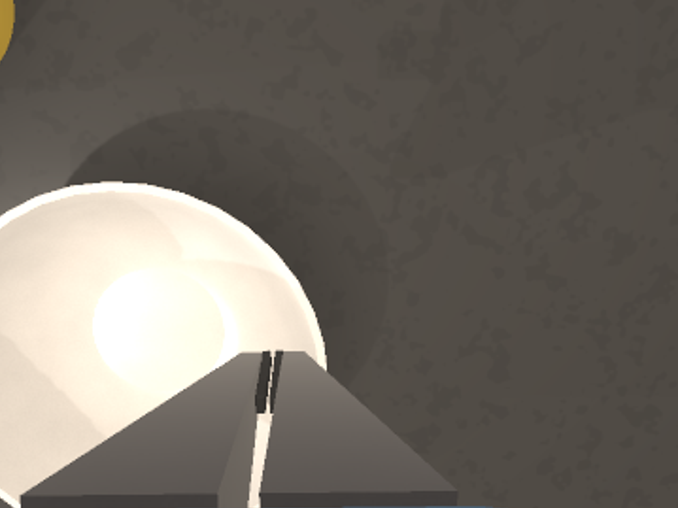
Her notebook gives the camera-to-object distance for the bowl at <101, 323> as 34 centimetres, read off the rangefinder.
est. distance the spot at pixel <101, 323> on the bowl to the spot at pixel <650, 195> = 32 centimetres
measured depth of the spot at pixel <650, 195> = 34 centimetres
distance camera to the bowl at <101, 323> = 34 centimetres
